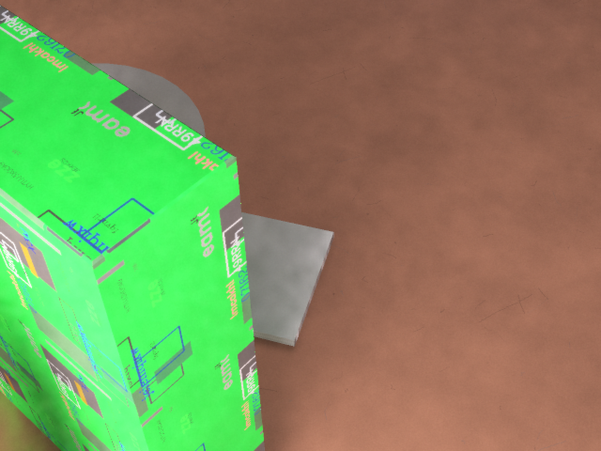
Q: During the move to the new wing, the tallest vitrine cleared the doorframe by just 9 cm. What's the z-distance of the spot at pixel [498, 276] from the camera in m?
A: ~0.539 meters.
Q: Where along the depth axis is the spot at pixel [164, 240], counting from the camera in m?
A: ~0.268 meters.
